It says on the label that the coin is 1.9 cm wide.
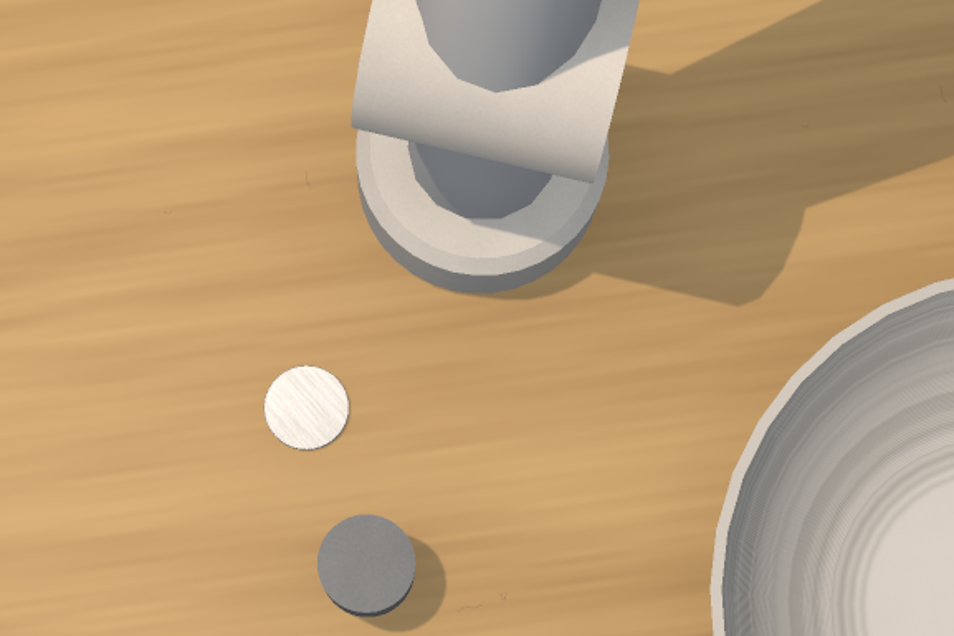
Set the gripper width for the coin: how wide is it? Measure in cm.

1.9 cm.

